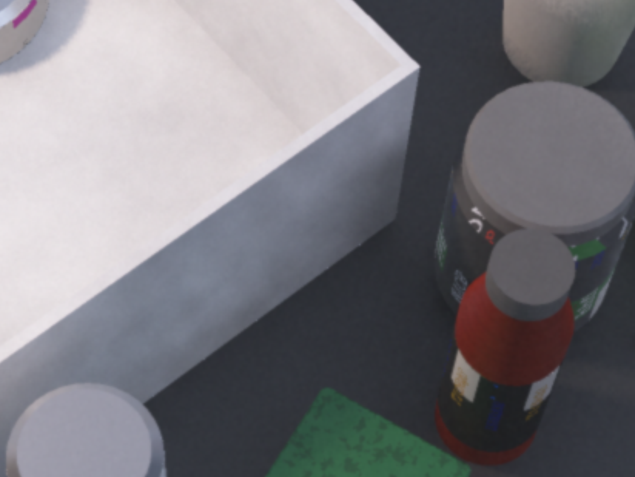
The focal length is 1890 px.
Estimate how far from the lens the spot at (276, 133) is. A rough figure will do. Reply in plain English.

The camera is separated from the spot at (276, 133) by 84 centimeters.

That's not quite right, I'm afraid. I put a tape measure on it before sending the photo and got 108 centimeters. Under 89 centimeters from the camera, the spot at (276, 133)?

Nope.

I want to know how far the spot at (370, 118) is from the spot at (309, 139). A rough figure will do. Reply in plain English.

From the spot at (370, 118) to the spot at (309, 139) it is 4 centimeters.

